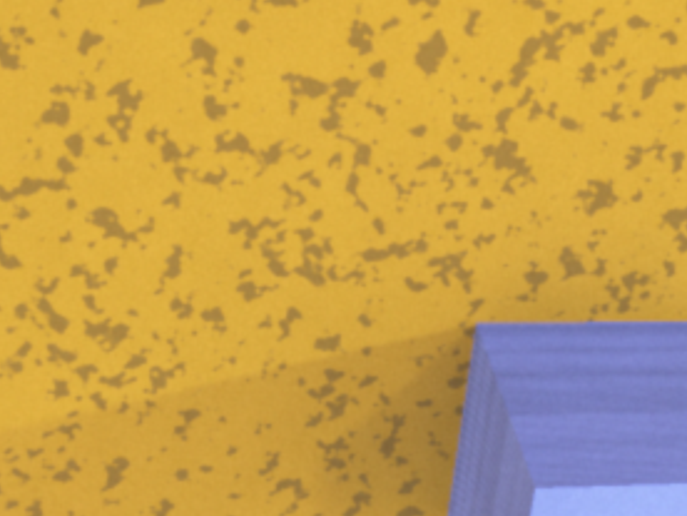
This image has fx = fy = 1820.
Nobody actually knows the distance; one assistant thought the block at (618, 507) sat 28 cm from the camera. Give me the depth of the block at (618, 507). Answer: I'd say 22.2 cm.
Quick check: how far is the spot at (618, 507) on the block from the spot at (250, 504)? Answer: It comes to 6 cm.
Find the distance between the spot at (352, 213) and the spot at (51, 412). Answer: roughly 4.9 cm
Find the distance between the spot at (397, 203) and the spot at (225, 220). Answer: The distance is about 2.2 cm.
